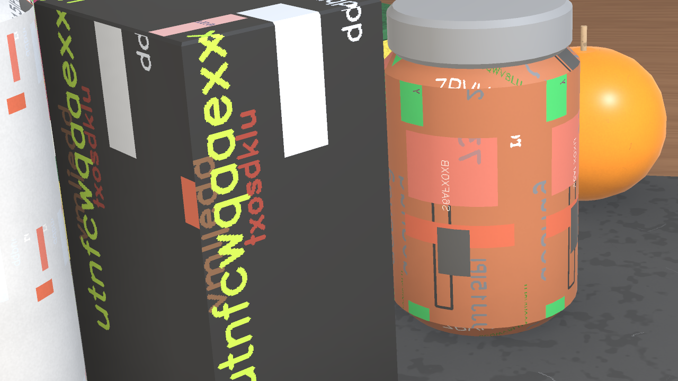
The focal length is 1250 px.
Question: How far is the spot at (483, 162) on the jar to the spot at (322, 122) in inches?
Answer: Around 3.1 inches

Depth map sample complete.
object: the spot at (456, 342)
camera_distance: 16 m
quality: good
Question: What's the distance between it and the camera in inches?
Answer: 16 m can't be right. It looks like about 16.3 inches.

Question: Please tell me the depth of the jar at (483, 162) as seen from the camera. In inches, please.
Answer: Around 15.4 inches

